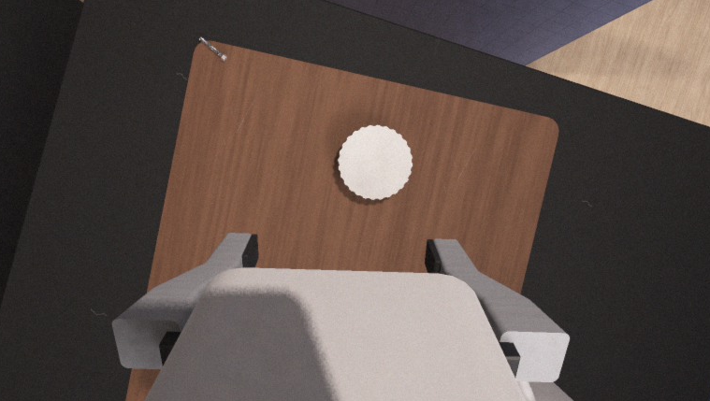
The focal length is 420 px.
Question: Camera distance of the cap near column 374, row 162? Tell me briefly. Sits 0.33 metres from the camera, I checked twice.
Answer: 0.33 metres.

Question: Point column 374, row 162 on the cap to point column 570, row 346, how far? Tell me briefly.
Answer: It comes to 0.238 metres.

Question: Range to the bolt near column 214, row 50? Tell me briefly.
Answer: Depth: 0.331 metres.

